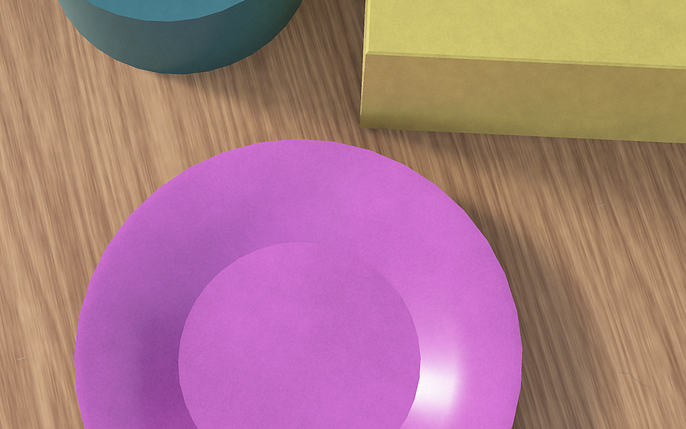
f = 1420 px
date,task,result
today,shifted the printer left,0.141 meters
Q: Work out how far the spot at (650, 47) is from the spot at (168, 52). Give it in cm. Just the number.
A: 16.3
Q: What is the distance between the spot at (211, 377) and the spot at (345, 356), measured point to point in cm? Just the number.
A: 4.5
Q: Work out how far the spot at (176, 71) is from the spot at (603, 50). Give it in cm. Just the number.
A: 15.6
